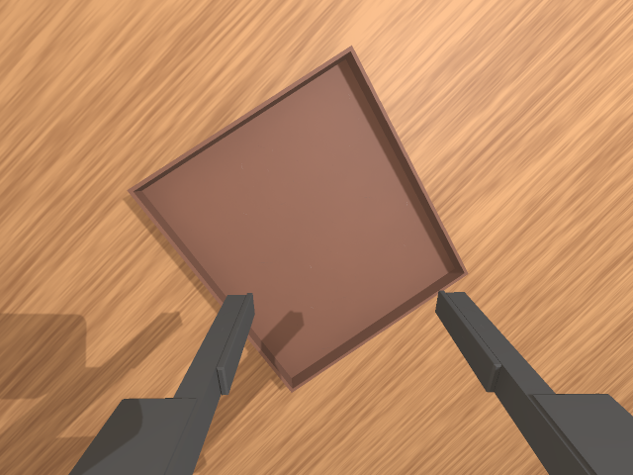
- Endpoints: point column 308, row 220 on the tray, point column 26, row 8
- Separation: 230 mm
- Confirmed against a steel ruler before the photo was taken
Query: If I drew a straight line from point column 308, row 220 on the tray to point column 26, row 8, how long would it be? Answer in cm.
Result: 23 cm.
